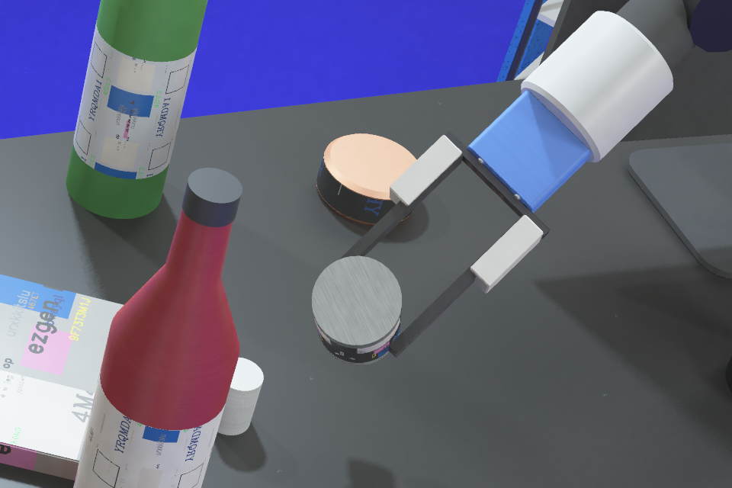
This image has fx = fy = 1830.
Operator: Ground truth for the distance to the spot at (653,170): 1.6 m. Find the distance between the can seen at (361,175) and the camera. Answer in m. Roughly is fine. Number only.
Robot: 1.44
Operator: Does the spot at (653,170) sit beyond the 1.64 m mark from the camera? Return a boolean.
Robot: false
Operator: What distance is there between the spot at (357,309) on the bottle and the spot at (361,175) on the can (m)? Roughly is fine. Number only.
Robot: 0.36
